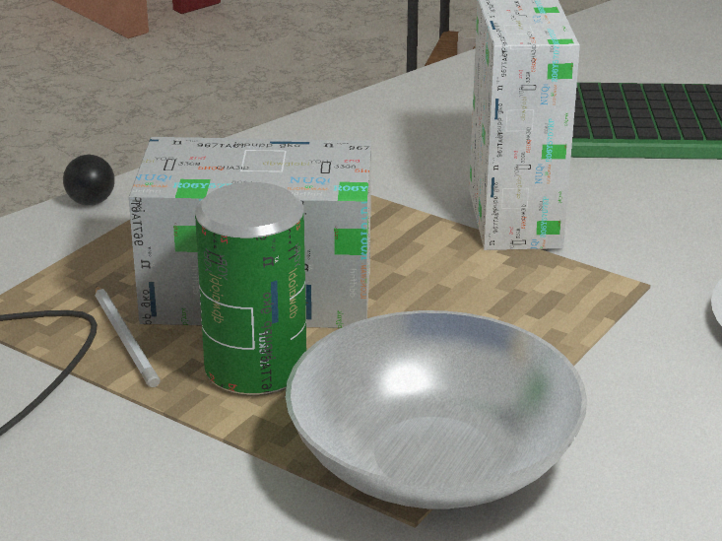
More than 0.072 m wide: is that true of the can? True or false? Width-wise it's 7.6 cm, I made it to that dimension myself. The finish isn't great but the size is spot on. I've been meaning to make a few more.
True

